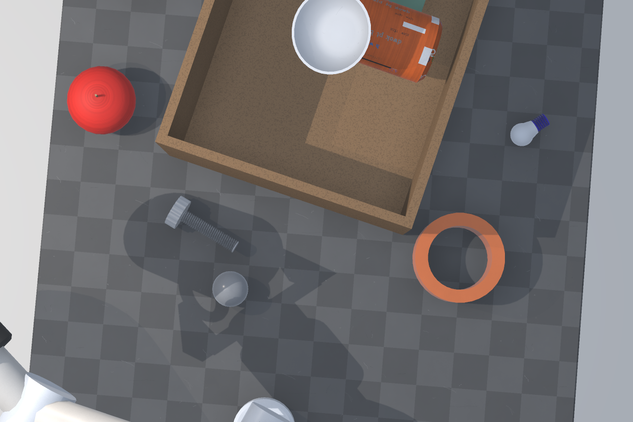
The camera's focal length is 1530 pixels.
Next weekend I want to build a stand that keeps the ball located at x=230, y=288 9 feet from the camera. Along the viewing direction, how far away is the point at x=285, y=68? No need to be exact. 6 feet
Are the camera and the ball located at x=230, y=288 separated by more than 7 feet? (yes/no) no
